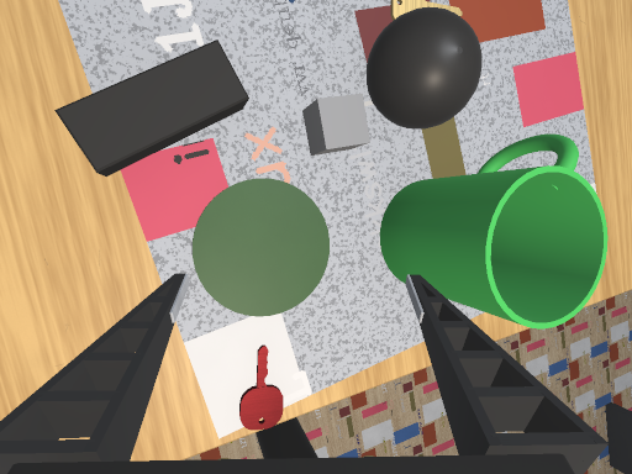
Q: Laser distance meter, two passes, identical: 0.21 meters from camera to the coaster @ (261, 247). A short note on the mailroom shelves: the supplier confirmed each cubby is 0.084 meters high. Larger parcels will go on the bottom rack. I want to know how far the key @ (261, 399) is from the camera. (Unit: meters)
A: 0.217 meters
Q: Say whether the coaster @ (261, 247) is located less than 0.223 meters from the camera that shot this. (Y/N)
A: Y
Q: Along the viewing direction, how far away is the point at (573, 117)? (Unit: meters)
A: 0.285 meters
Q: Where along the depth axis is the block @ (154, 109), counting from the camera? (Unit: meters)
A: 0.168 meters
